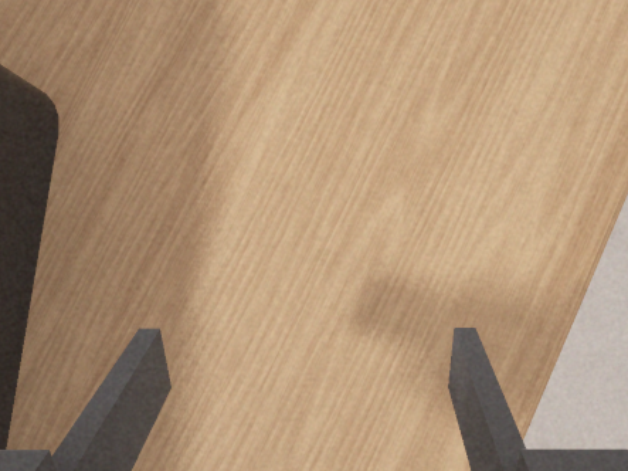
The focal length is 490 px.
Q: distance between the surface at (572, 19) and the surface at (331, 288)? About 4.5 in.
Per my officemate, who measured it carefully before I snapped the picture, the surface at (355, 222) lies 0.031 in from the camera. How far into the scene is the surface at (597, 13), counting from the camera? Roughly 6 in.
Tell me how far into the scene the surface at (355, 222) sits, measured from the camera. It looks closer to 6.1 in, so I'd double-check that 0.031 in.
